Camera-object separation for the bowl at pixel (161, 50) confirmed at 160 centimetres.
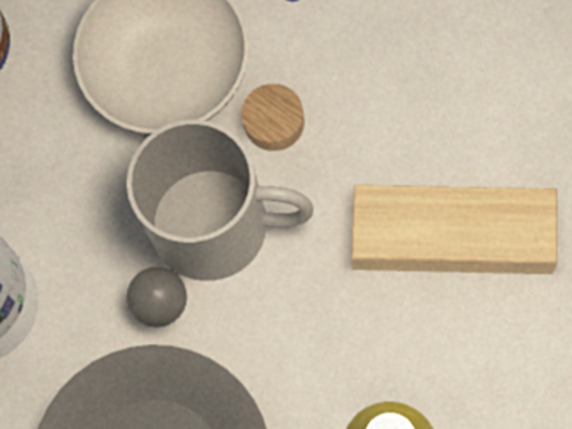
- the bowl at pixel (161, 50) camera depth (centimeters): 160
